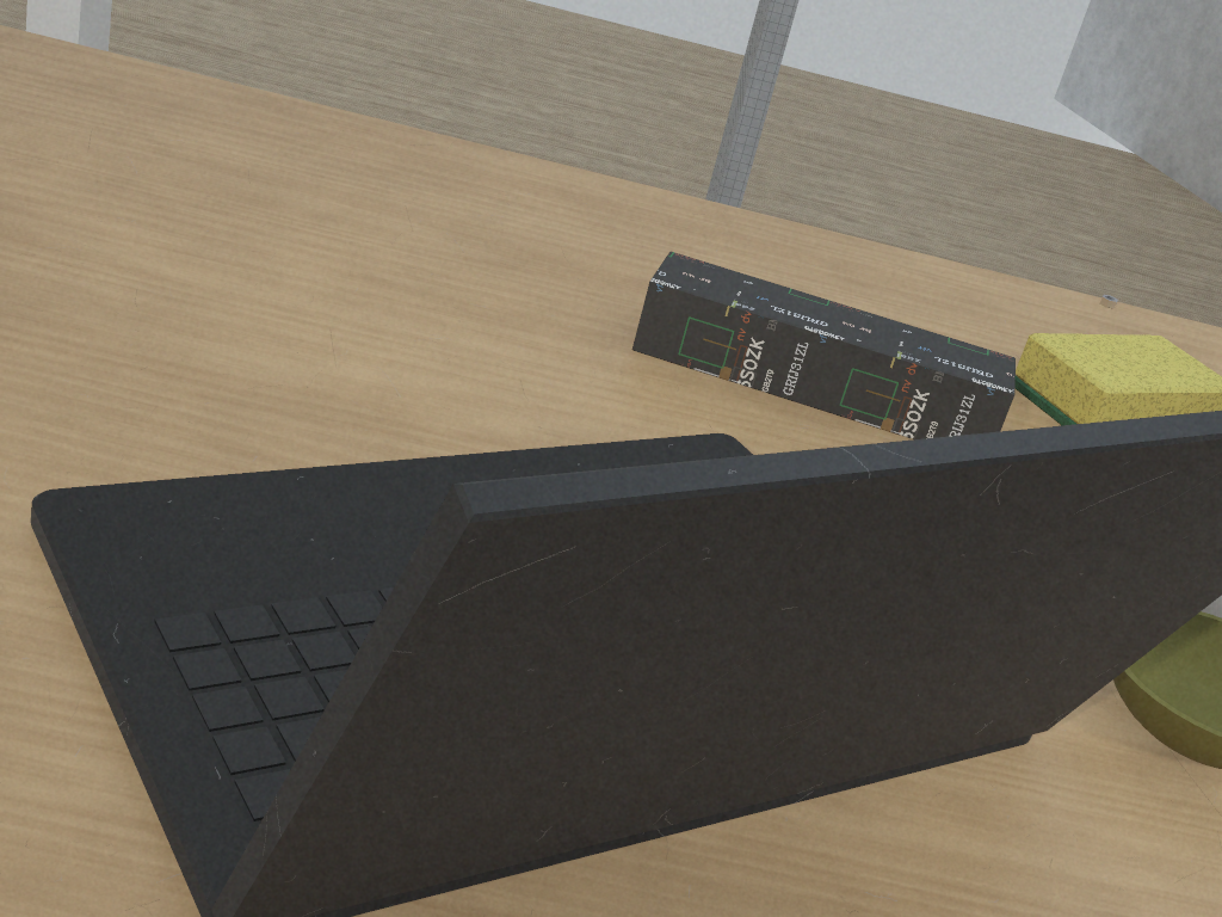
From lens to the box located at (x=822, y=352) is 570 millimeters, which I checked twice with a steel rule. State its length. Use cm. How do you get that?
Depth = 57.0 cm (from the question)
Edge pixels: (645, 299), (1007, 412)
Span in the image = √((1007 - 645)² + (412 - 299)²) = 379 px
Focal length ≈ 1540 px
Real span = depth × span in the image / focal length = 57.0 × 379 / 1540 = 14.0 cm
